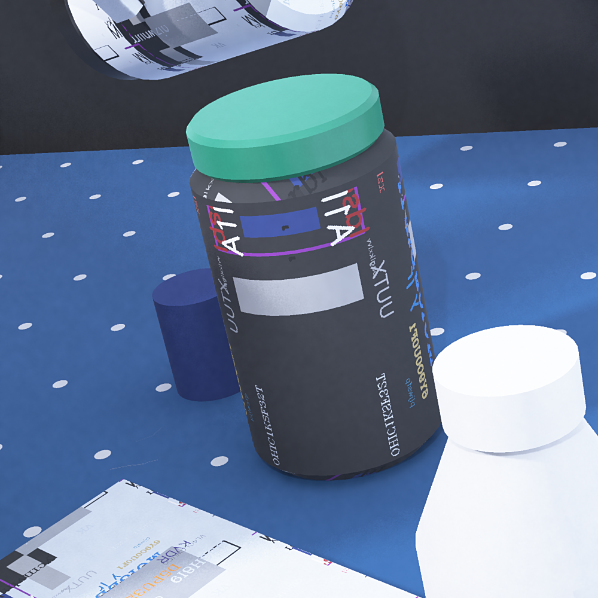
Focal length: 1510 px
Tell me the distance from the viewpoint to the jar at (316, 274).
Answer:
498 mm
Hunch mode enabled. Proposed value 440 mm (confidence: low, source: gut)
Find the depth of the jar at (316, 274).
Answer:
498 mm
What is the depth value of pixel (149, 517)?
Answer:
519 mm
